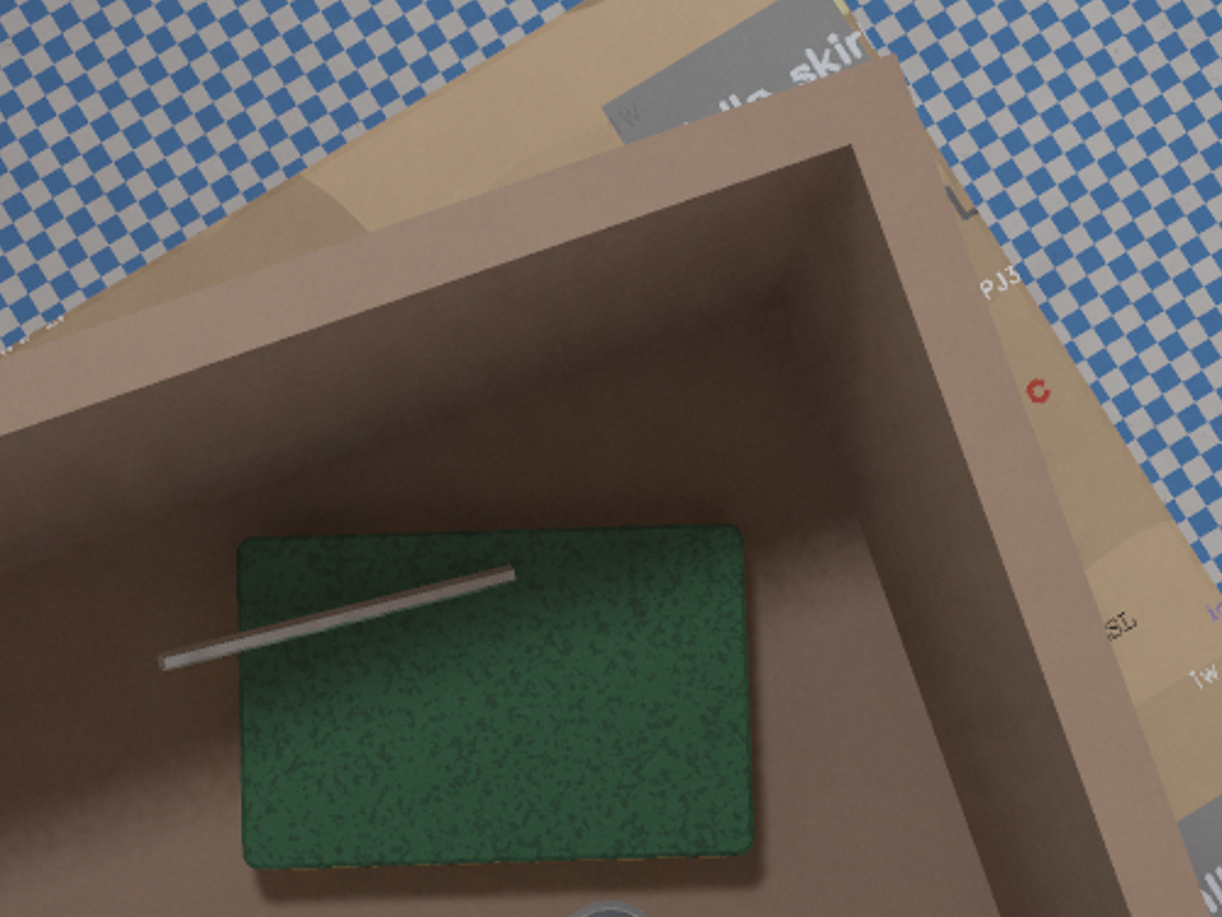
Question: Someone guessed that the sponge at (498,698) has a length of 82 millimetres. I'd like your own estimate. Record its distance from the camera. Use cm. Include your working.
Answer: Physical span ~ 11.0 cm
Opposite edges: (240, 704), (747, 689)
Span in the image = sqrt((747 - 240)**2 + (704 - 689)**2) = 507 px
Focal length ~ 4450 px
Depth = focal length * physical span / span in the image = 4450 * 11.0 / 507 = 96.5 cm
